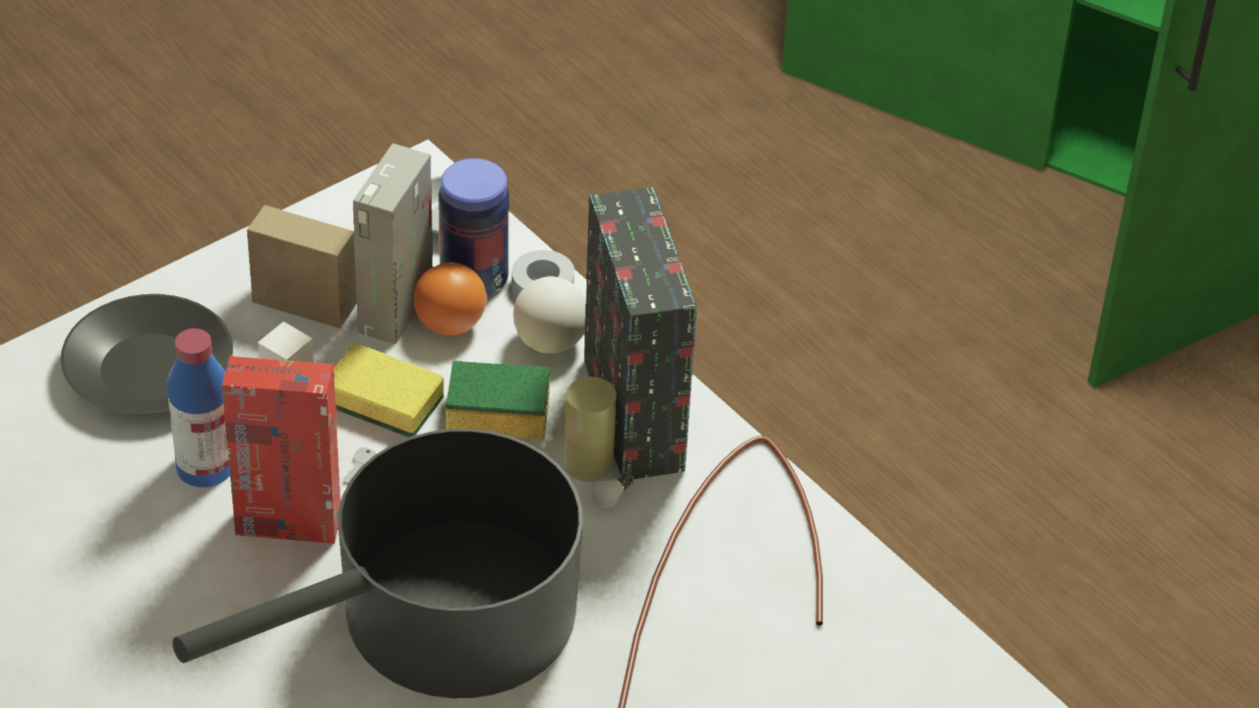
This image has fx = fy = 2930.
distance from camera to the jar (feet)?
8.8
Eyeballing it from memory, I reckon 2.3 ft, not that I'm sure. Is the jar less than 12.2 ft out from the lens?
Yes.
